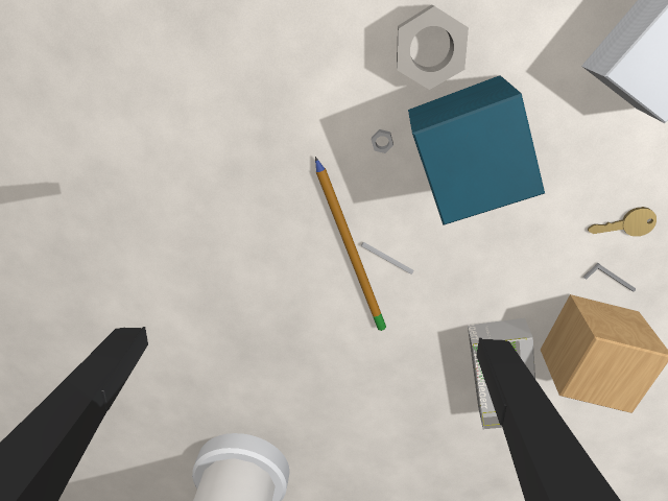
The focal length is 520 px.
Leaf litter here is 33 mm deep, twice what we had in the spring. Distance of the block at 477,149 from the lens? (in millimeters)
~279 mm

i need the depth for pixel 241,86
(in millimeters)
~332 mm

